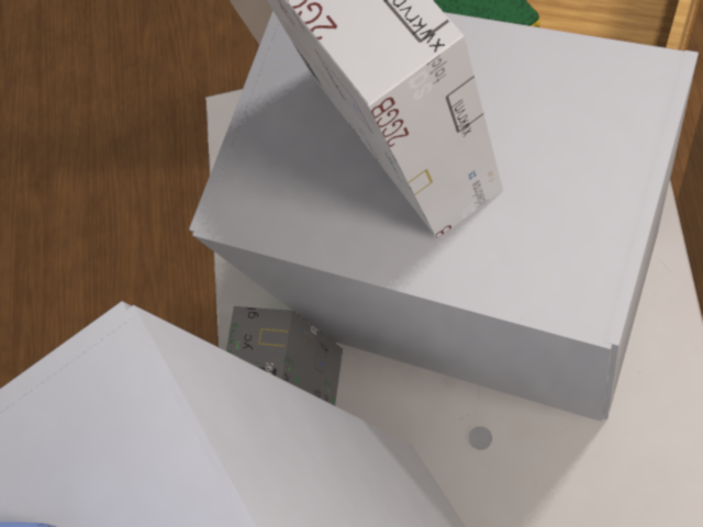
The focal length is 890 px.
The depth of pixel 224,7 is 2.251 metres.
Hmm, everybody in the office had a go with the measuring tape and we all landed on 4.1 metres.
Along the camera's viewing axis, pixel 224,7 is 4.1 metres out.
